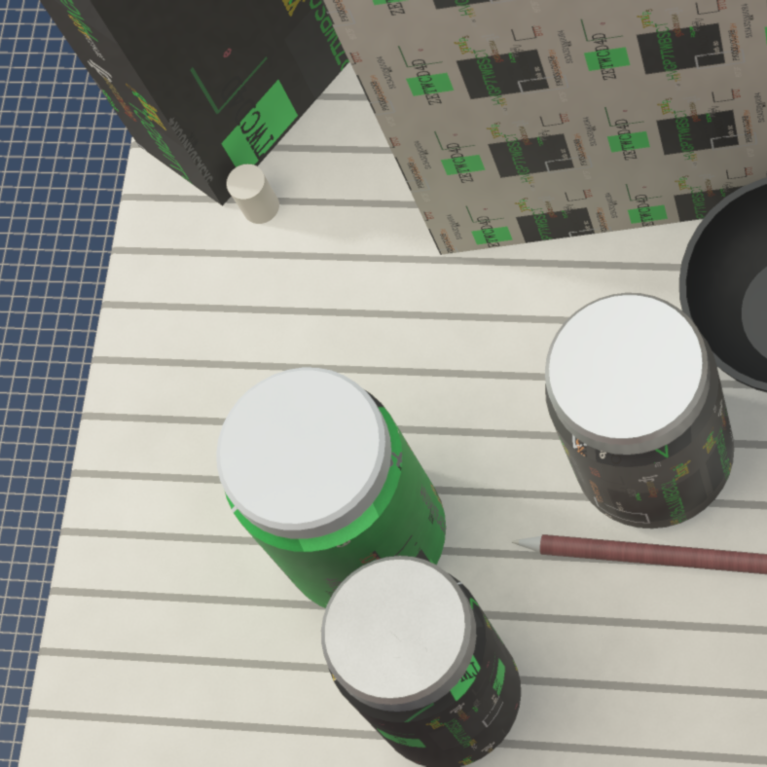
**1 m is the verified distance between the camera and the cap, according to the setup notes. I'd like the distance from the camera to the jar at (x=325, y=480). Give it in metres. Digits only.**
0.855

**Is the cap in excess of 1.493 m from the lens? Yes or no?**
No.

